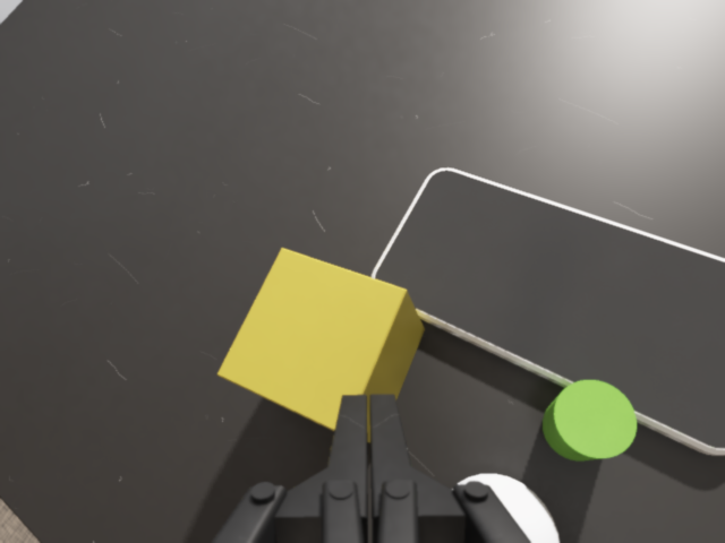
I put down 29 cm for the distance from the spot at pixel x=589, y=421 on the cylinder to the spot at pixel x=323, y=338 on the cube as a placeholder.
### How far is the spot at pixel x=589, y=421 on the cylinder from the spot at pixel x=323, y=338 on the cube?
About 8.9 cm

